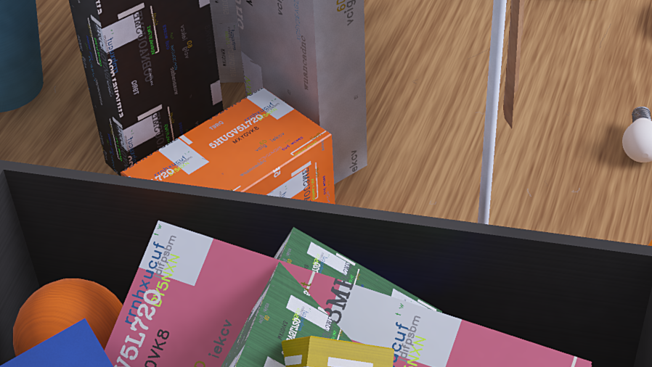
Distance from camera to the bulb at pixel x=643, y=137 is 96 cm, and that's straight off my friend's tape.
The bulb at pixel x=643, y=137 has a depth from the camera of 96 cm.
